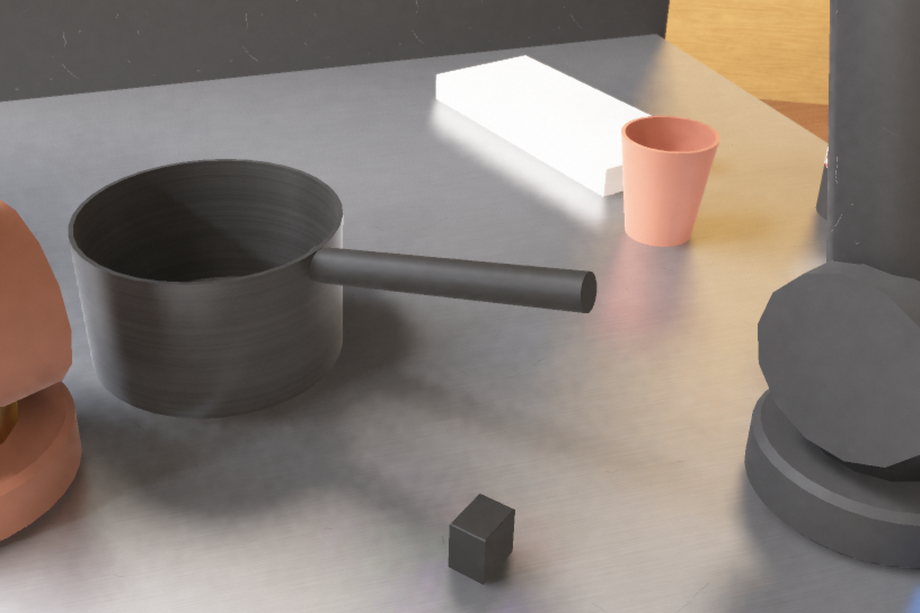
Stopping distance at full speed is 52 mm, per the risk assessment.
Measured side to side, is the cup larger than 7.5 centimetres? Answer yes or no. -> No.
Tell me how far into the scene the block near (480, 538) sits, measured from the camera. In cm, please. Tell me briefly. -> Looks like 54.1 centimetres.
